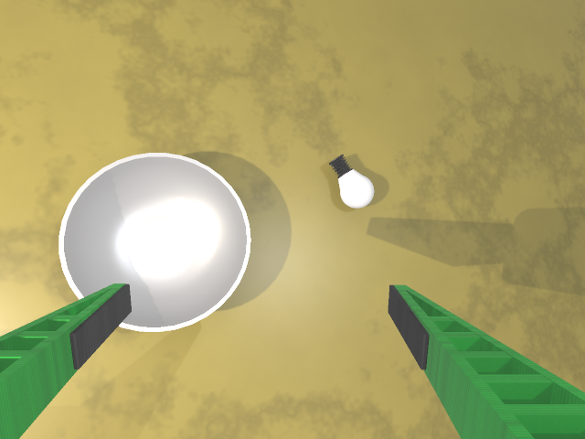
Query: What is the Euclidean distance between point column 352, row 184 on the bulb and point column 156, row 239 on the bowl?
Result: Estimated: 175 mm.
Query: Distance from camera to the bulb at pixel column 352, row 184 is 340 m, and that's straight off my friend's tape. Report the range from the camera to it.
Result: Roughly 336 mm. The 340 m figure must have the wrong number or unit.
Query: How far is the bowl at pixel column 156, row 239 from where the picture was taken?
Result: I'd estimate 299 mm.
